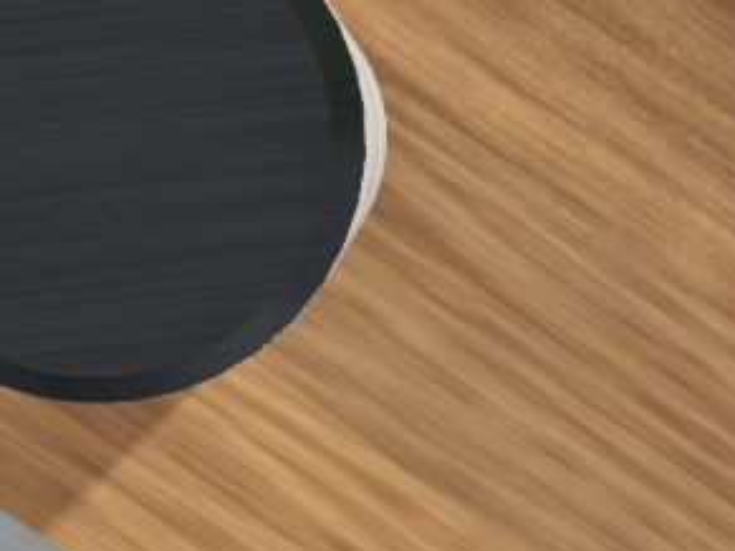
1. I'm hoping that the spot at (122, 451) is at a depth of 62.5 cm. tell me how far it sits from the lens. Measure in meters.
About 0.3 m from the camera.
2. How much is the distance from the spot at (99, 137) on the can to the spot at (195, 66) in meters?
They're about 0.014 m apart.
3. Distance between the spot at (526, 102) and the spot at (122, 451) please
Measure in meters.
Roughly 0.112 m in a straight line.
